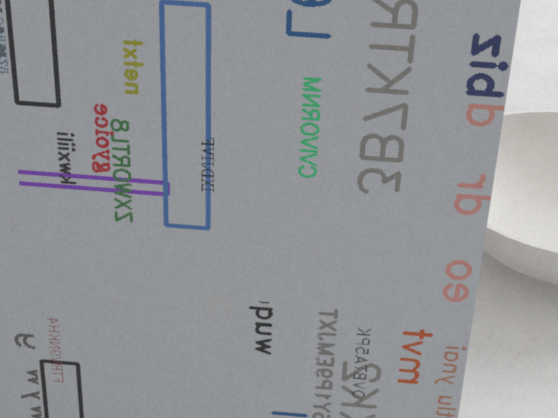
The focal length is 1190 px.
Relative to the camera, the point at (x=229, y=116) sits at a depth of 15.3 inches.
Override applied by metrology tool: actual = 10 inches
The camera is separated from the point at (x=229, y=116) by 10 inches.
